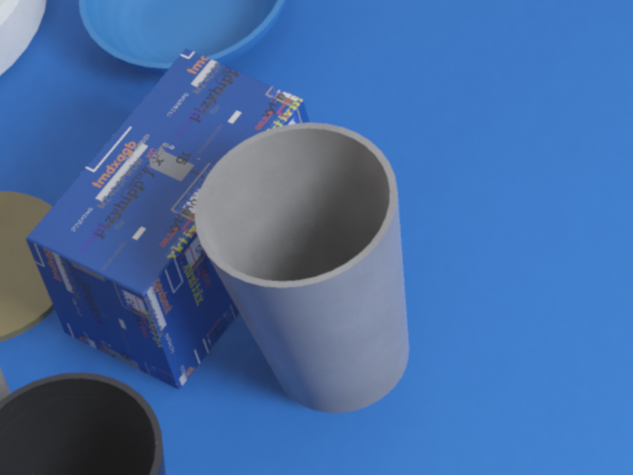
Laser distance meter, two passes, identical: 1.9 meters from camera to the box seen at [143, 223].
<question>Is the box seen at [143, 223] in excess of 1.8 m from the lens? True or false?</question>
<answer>True.</answer>
